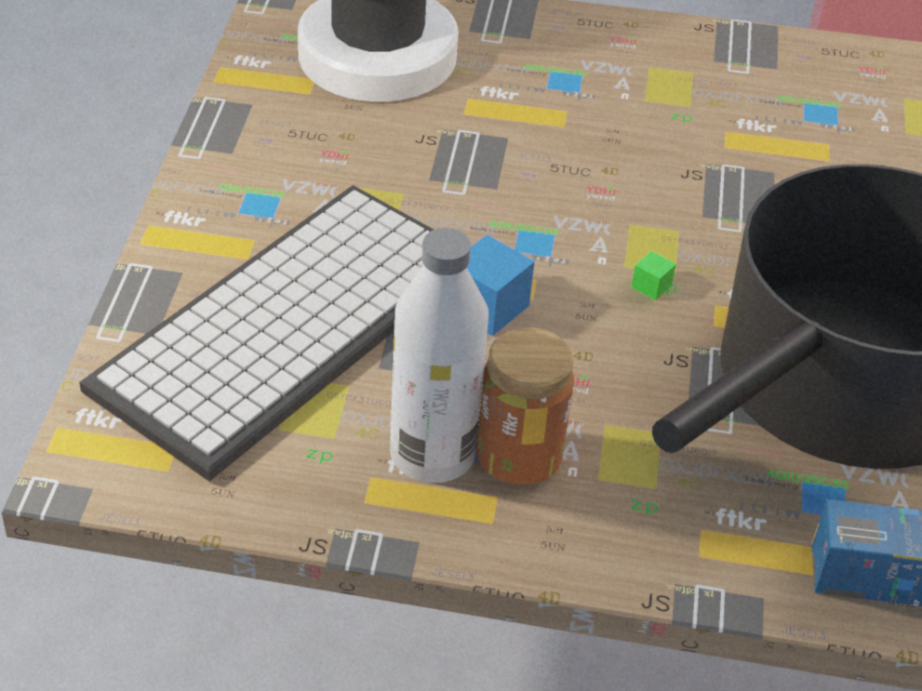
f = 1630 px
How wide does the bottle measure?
Around 5.8 centimeters.
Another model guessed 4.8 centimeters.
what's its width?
Around 5.8 centimeters.
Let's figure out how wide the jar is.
Around 5.8 centimeters.
